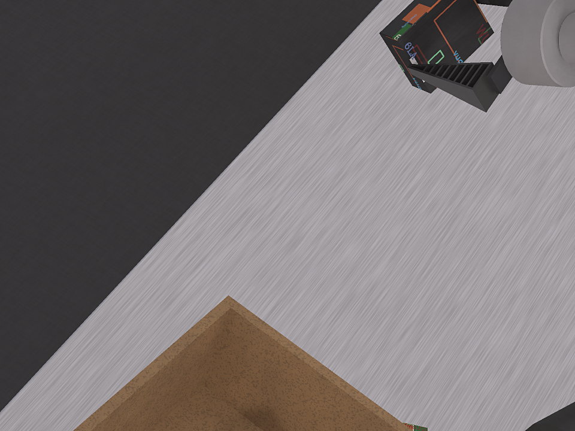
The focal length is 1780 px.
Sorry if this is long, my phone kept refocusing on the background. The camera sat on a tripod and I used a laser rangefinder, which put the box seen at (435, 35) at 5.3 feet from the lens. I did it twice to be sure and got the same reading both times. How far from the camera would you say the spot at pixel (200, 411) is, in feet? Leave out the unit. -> 5.6
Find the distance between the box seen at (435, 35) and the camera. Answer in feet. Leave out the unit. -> 5.3
